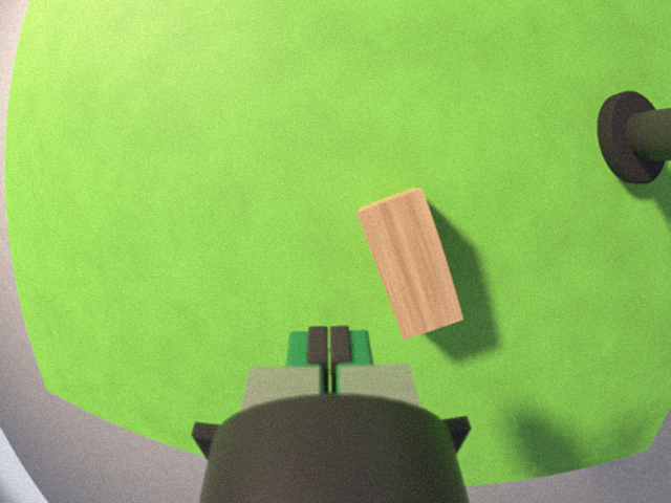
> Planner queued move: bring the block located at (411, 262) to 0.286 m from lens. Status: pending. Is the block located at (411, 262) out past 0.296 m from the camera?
no
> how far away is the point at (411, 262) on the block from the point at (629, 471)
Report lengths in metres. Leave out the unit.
2.399
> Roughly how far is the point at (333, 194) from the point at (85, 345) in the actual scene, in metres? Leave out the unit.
0.406
